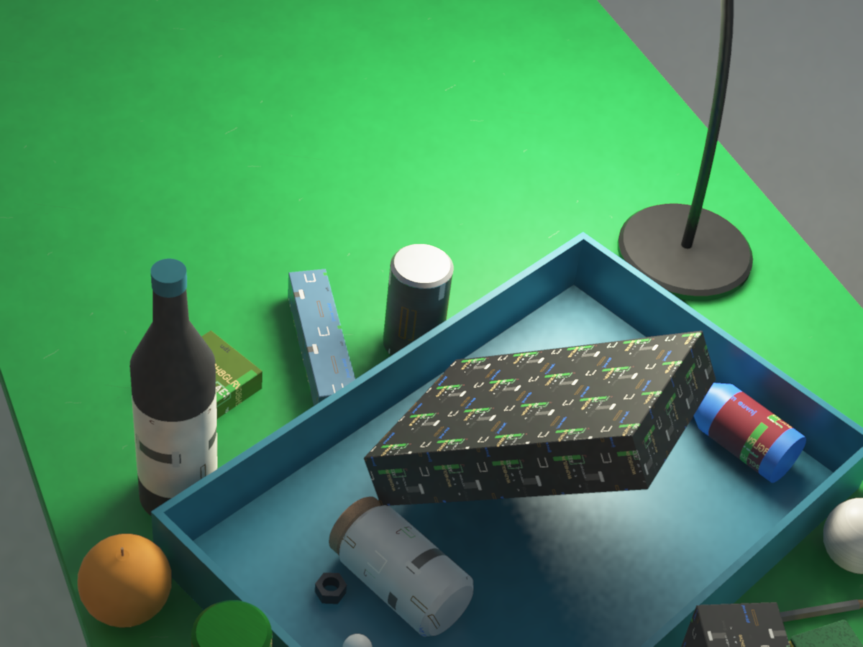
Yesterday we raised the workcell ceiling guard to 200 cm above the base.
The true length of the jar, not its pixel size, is 14 cm.
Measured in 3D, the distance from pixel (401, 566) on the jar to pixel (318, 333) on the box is 33 cm.
